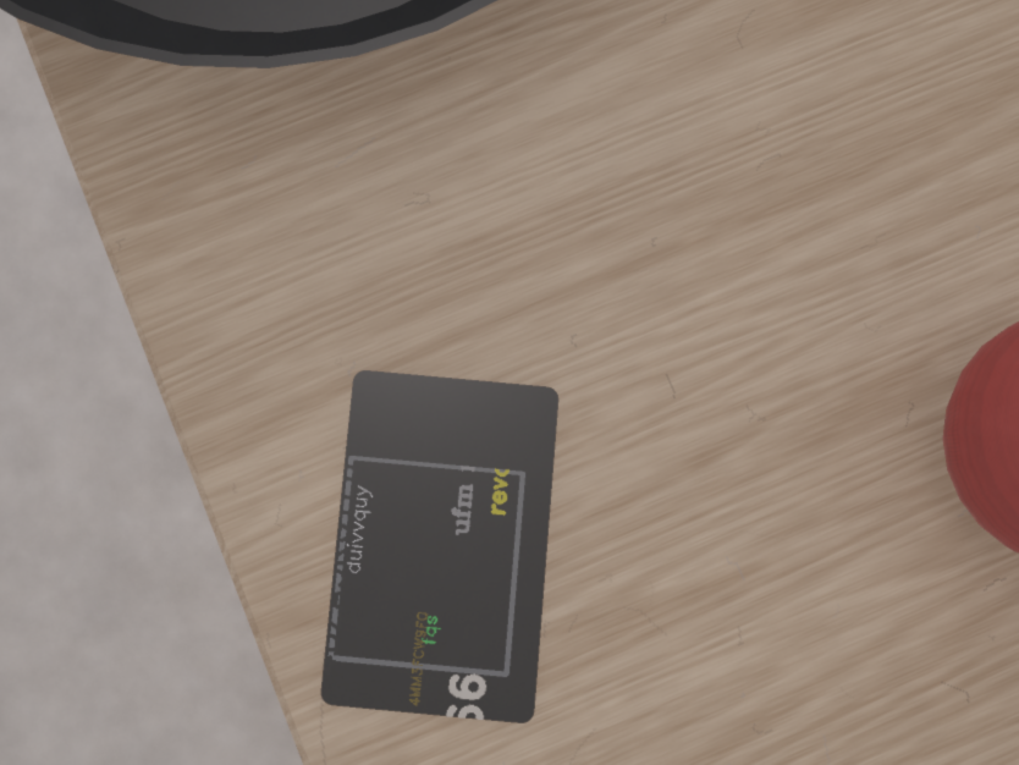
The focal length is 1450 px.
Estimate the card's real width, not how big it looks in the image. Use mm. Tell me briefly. roughly 53 mm
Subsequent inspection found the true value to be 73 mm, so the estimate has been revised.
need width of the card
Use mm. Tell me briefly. No need to estimate: it's 73 mm.
